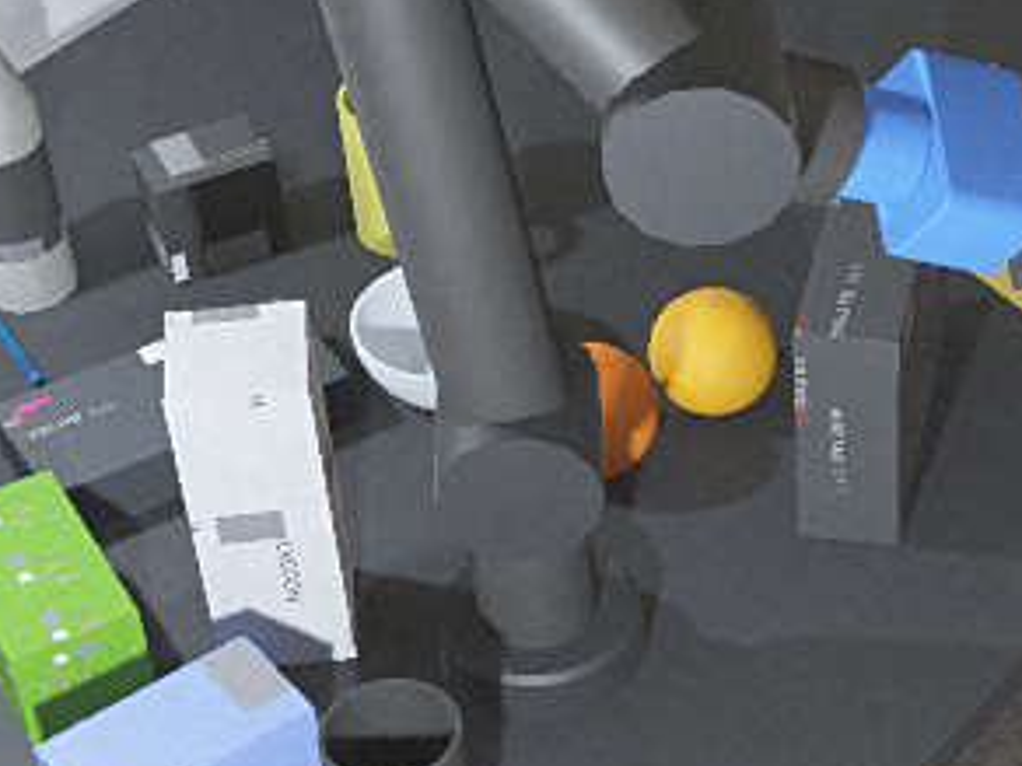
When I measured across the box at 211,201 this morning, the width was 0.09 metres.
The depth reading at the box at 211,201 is 1.91 metres.
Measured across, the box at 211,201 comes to 0.09 metres.
